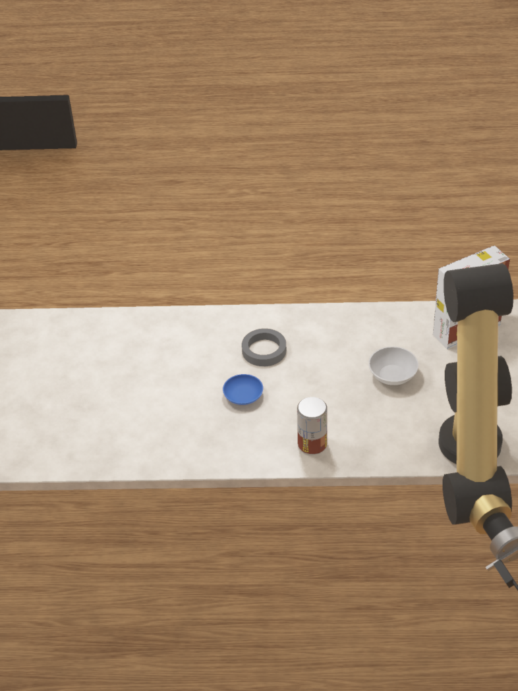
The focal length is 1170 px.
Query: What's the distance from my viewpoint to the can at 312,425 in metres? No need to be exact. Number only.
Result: 2.5
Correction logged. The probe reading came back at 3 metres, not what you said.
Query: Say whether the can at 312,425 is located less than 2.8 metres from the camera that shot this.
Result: no
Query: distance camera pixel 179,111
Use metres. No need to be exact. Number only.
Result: 5.7
